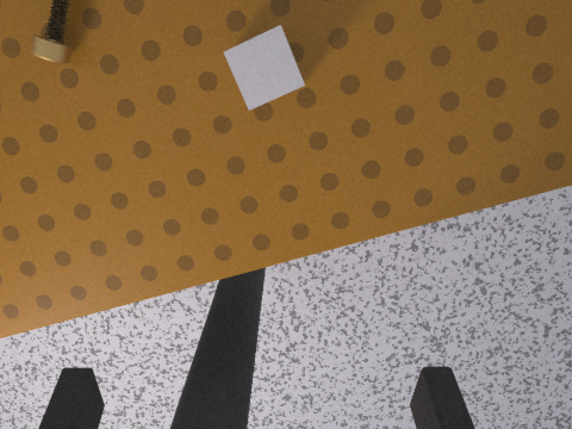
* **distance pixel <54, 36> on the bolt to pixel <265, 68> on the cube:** 17.8 centimetres
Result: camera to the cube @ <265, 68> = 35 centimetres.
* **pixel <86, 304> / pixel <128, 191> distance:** 12.9 centimetres
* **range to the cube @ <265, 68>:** 35 centimetres
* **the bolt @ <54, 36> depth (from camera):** 36.8 centimetres
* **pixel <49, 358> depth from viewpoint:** 119.1 centimetres
